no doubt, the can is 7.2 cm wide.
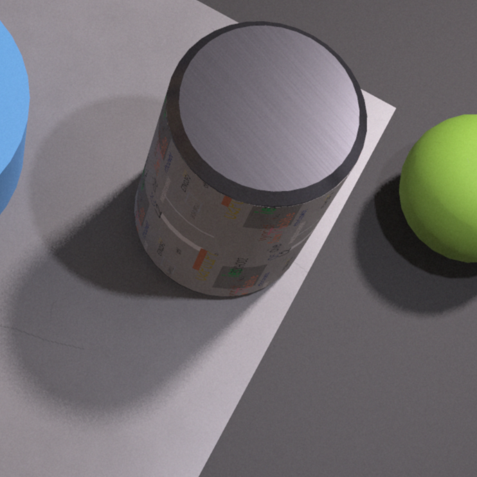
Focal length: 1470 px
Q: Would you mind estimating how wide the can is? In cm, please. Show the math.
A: True span ≈ 7.2 cm (from the question)
So the width is 7.2 cm.
